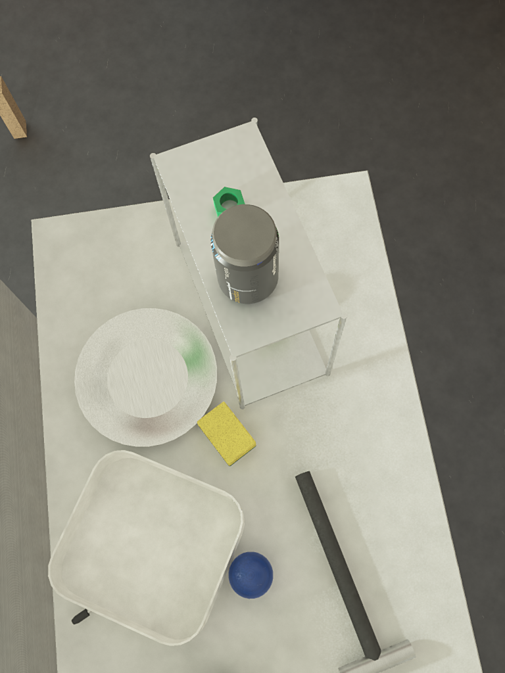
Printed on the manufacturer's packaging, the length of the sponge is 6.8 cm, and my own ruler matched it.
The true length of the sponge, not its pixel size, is 6.8 cm.
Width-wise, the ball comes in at 5 cm.
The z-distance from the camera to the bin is 84.5 cm.
